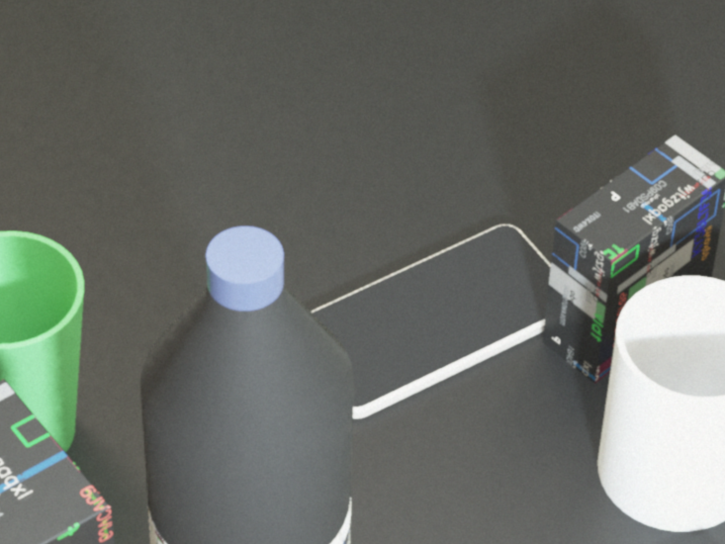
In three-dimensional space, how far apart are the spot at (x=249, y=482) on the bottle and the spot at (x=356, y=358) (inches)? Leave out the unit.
12.8
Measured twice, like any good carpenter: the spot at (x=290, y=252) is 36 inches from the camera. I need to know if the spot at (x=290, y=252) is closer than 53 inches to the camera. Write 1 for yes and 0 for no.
1
